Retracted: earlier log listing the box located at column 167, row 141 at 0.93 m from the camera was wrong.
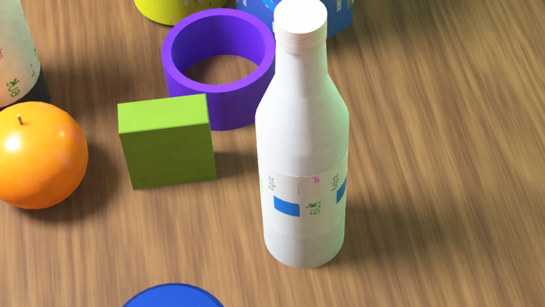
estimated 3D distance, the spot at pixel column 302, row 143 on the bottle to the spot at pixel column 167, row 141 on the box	0.153 m
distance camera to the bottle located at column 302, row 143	0.616 m
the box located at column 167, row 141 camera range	0.734 m
